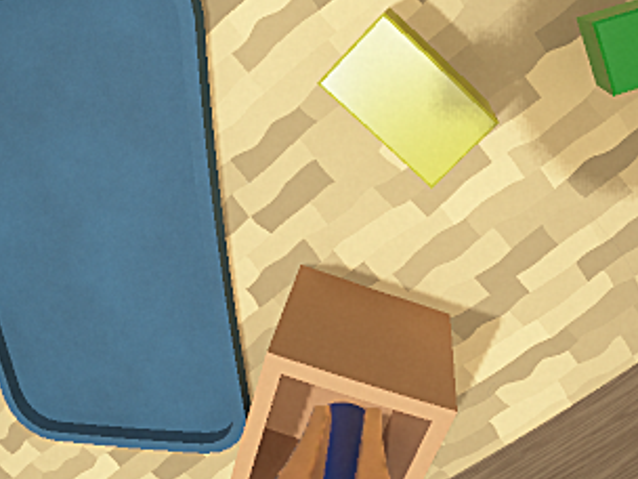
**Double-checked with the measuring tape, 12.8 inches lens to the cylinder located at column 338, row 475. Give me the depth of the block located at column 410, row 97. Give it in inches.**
10.5

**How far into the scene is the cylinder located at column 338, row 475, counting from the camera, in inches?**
12.8

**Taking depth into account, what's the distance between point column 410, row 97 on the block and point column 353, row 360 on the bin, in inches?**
4.5

